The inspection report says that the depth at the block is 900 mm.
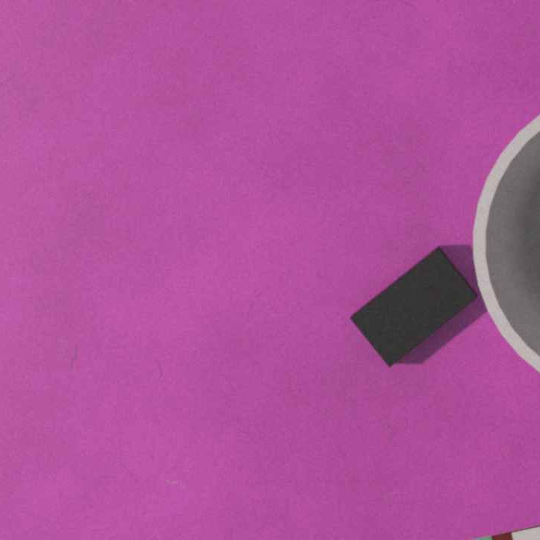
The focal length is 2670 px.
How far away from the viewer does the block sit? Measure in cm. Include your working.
Depth ~ 90.0 cm (given)
Answer: 90.0 cm
